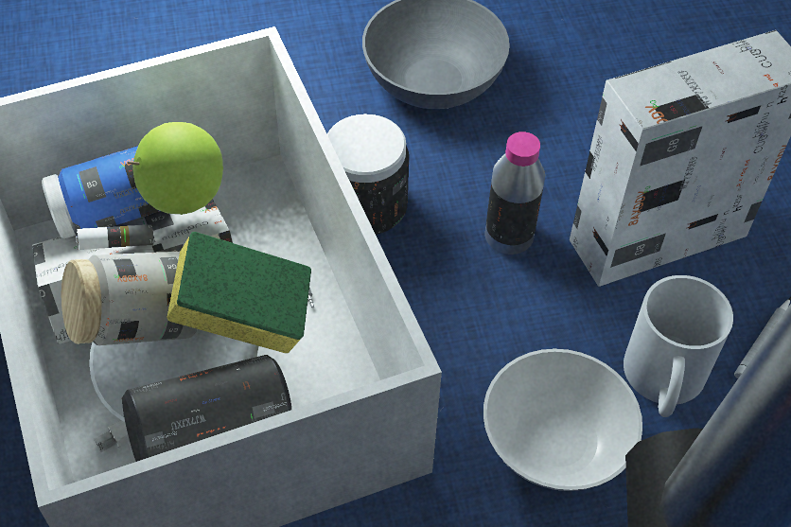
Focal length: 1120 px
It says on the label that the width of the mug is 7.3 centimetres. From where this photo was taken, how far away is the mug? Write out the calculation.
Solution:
Actual size = 7.3 cm (your figure)
Opposite edges: (635, 325), (714, 363)
Apparent size = √((714 - 635)² + (363 - 325)²) = 88 px
Distance from the camera = focal length · actual size / apparent size = 1120 · 7.3 / 88 = 92.9 cm
